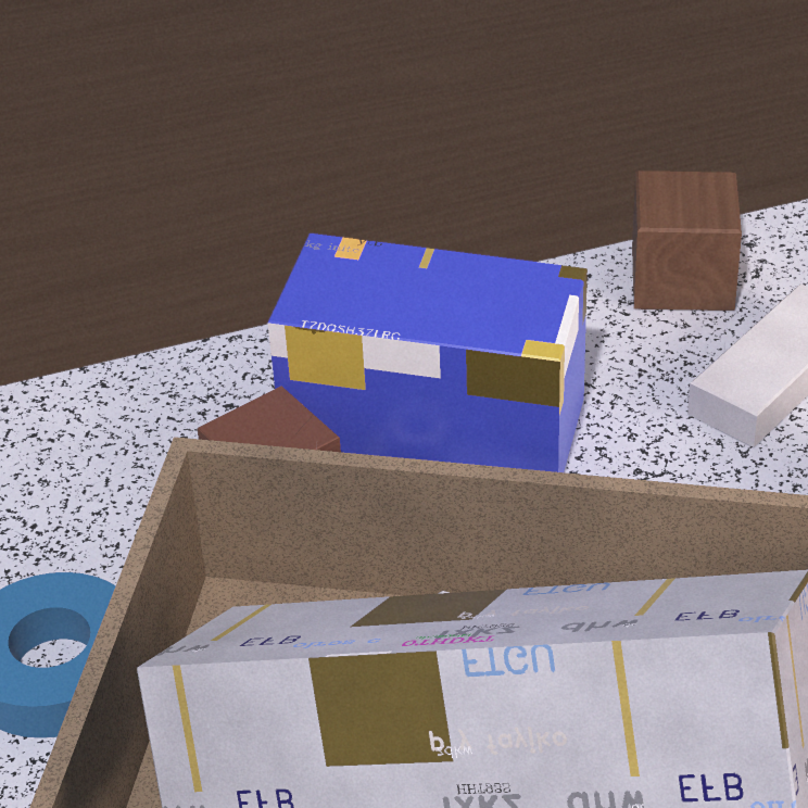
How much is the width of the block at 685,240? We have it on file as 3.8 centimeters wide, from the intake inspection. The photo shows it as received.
3.8 centimeters
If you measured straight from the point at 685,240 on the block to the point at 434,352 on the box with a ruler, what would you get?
12.4 centimeters
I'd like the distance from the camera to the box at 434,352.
63.6 centimeters
